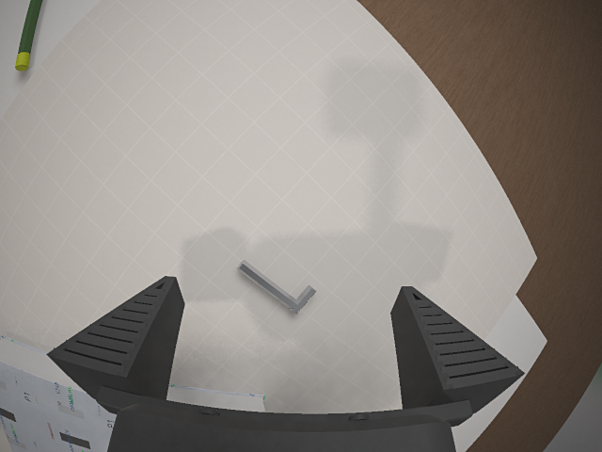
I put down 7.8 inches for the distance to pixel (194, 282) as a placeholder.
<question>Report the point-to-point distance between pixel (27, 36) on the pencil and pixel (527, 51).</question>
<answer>The vector from pixel (27, 36) on the pencil to pixel (527, 51) has a length of 82.3 inches.</answer>
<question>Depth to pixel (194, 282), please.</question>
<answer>The camera depth at pixel (194, 282) is 5.9 inches.</answer>
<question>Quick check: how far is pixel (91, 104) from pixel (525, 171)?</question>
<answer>The Euclidean distance from pixel (91, 104) to pixel (525, 171) measures 70.5 inches.</answer>
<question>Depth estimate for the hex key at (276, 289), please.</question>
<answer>Relative to the camera, the hex key at (276, 289) sits at a depth of 6.1 inches.</answer>
